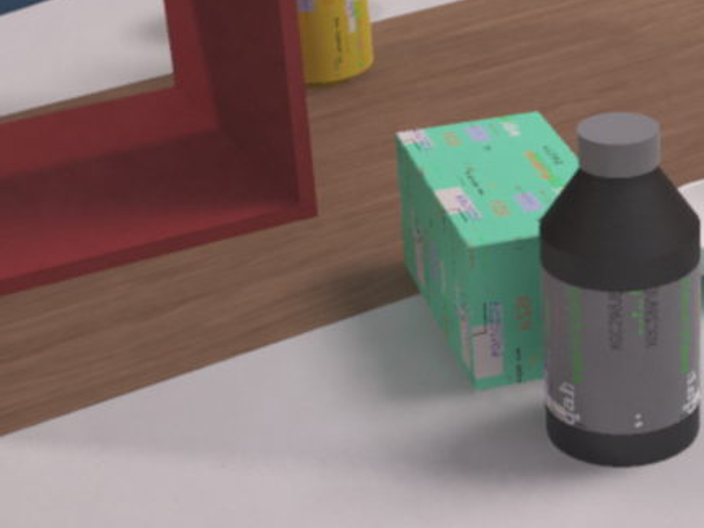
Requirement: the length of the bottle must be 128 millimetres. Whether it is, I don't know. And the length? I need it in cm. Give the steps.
Distance ~ 67.6 cm
Endpoints: (620, 113), (620, 466)
Span in the image = 466 - 113 = 353 px
Focal length ~ 1810 px
Real span = distance * span in the image / focal length = 67.6 * 353 / 1810 = 13.2 cm
